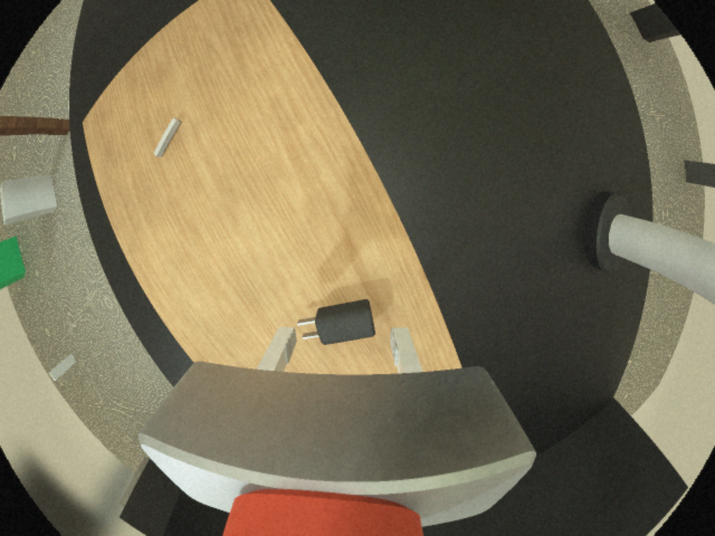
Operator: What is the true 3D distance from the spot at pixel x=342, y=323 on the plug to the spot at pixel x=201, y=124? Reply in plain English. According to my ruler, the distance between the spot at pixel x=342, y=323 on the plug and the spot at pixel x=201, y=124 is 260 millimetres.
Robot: It's 260 millimetres.
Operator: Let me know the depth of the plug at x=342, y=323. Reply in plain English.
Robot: Depth: 233 millimetres.
